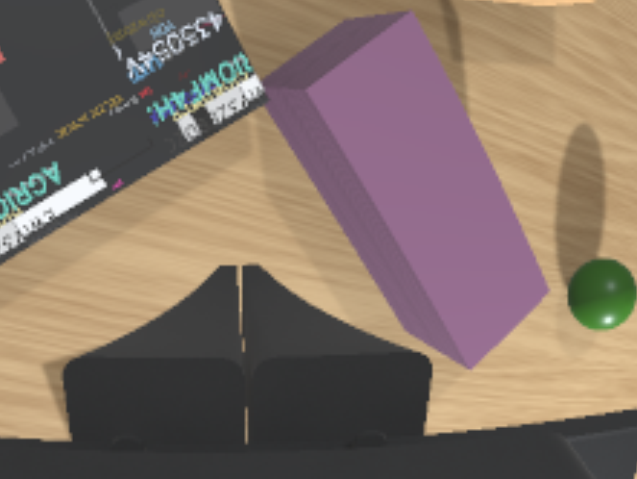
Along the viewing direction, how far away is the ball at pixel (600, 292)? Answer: around 14.7 inches
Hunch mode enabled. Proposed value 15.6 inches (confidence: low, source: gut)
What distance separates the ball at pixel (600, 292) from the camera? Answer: around 14.7 inches
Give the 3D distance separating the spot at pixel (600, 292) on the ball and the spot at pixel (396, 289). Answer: around 5.3 inches
